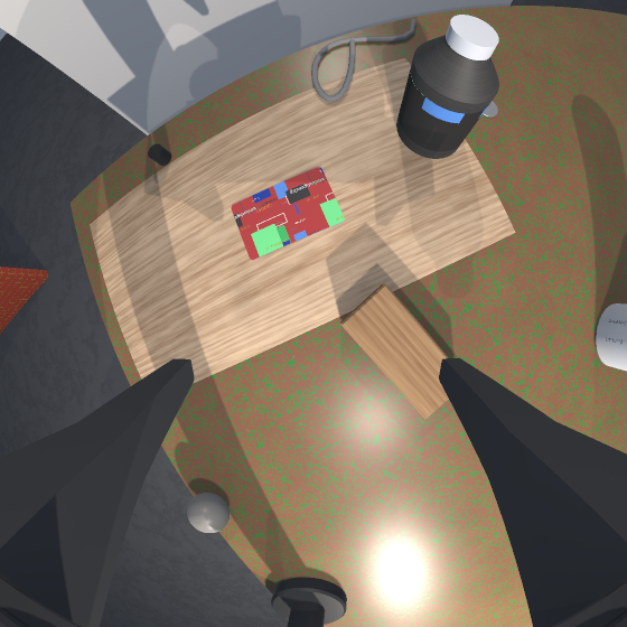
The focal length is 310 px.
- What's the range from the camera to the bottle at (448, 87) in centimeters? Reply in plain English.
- Along the camera's viewing axis, the bottle at (448, 87) is 14.5 cm out.
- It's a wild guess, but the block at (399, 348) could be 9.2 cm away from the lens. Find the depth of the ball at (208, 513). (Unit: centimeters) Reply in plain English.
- The distance from the camera to the ball at (208, 513) is 23.6 cm.
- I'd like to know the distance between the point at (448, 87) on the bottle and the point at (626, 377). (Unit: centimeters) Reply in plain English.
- The vector from the point at (448, 87) on the bottle to the point at (626, 377) has a length of 35.2 cm.
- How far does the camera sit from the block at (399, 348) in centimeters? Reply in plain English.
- The camera sees the block at (399, 348) at a depth of 21.9 cm.
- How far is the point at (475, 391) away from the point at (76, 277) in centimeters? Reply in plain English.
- The straight-line distance between the point at (475, 391) and the point at (76, 277) is 148.6 cm.
